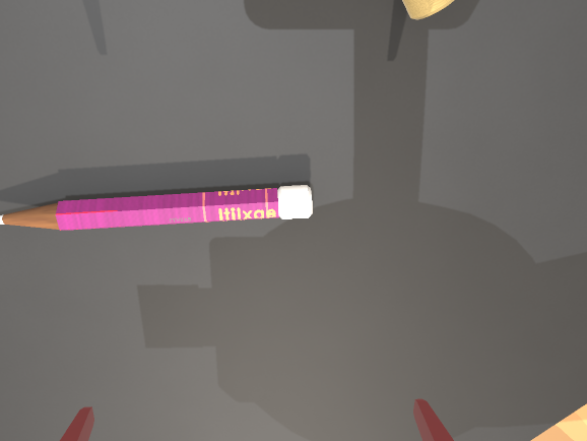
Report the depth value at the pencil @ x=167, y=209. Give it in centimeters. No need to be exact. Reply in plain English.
Estimated at 14 cm.
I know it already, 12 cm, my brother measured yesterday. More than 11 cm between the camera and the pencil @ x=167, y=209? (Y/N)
Y
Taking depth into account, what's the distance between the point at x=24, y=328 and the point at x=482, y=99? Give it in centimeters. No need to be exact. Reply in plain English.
14 cm
